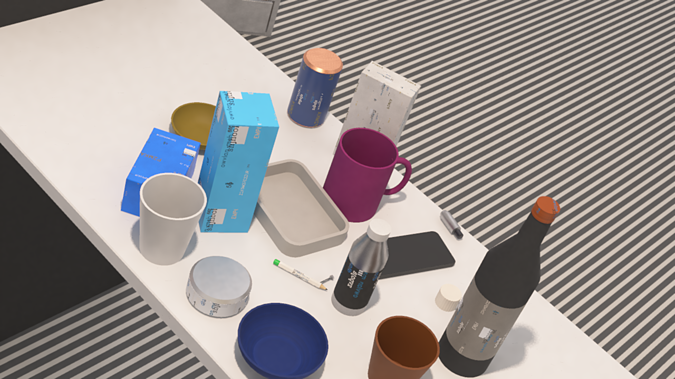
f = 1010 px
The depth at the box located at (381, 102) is 1.55m.
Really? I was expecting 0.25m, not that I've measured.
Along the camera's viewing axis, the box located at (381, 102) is 1.55m out.
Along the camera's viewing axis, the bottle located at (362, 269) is 1.34m out.
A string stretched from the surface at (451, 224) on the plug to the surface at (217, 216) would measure 0.38m.
